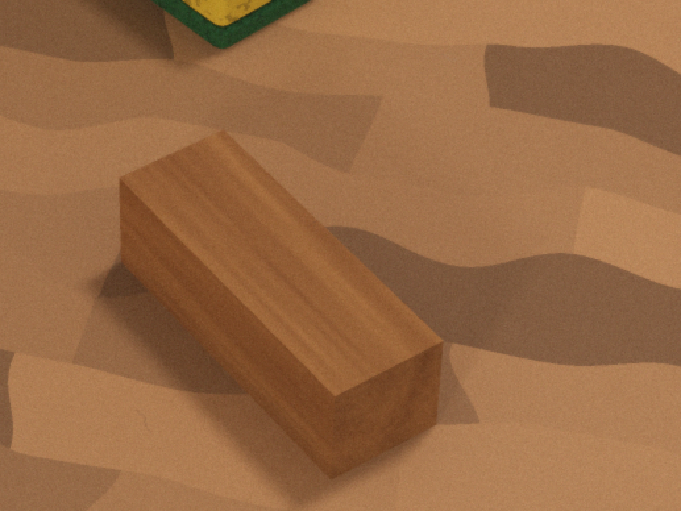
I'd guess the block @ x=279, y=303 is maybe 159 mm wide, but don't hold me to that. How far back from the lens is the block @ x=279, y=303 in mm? 610
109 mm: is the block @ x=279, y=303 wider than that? no
